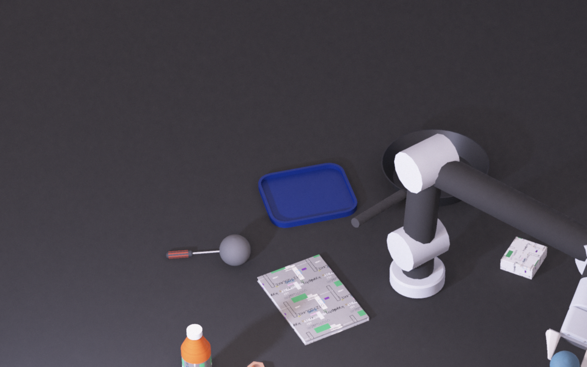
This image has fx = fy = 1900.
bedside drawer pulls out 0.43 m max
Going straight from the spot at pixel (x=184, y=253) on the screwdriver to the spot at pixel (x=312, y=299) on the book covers 0.3 m.
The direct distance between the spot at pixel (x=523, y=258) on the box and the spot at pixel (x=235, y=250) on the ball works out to 0.6 m.
